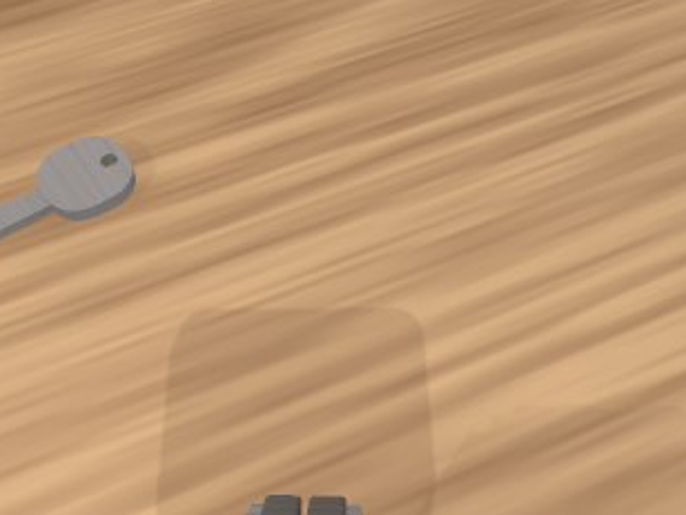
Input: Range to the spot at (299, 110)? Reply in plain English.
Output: I'd estimate 22.1 centimeters.
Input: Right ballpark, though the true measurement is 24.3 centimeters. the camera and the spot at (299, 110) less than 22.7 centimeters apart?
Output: no
